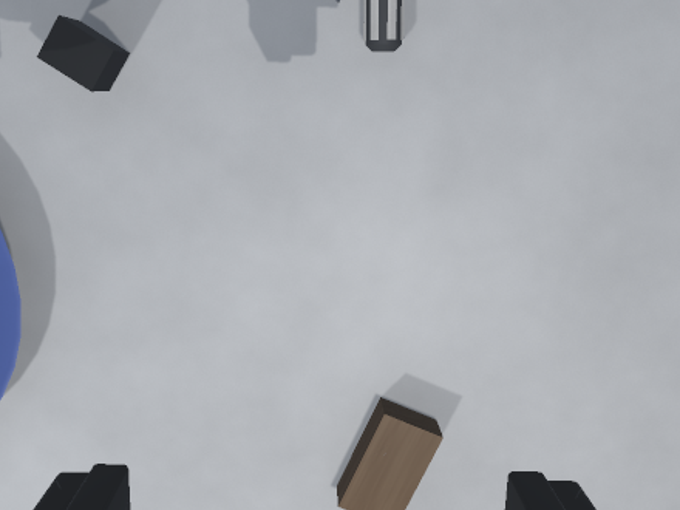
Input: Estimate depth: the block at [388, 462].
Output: 404mm
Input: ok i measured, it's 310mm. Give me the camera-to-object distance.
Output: 310mm
